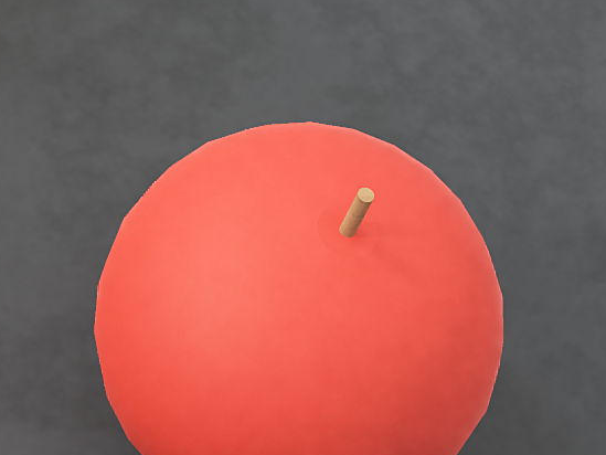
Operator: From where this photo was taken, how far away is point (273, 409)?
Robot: 335 mm
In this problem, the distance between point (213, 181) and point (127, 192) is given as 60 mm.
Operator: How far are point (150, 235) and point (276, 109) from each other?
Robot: 79 mm
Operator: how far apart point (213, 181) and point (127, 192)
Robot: 60 mm
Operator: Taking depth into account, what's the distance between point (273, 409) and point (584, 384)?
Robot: 89 mm
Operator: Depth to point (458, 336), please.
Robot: 332 mm
